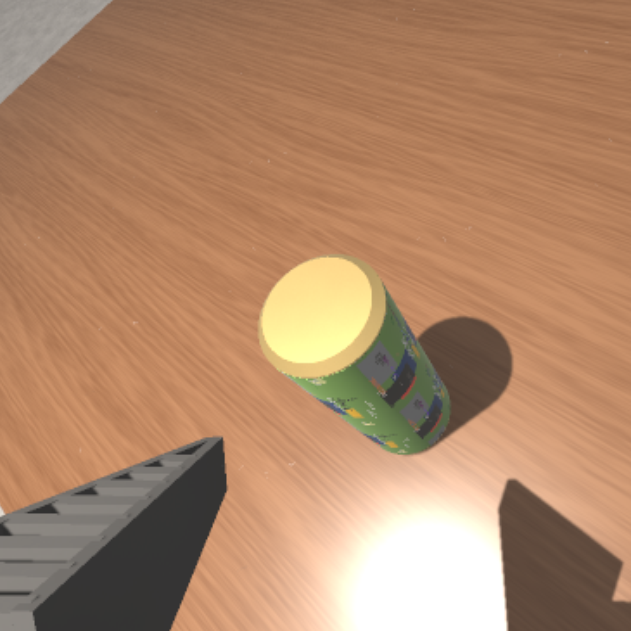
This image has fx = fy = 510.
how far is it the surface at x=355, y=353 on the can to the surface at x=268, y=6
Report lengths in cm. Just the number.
55.6
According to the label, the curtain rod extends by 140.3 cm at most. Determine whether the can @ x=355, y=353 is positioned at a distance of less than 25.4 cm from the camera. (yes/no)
Yes
